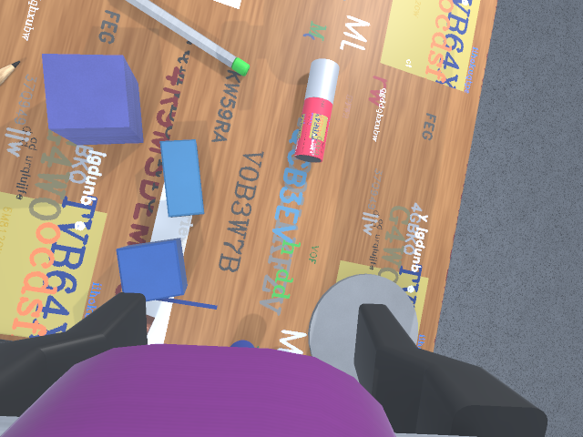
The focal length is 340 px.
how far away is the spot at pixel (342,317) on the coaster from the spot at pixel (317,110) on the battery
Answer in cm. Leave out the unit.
15.3
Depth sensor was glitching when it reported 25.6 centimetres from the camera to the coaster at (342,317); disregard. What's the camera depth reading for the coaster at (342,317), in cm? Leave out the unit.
26
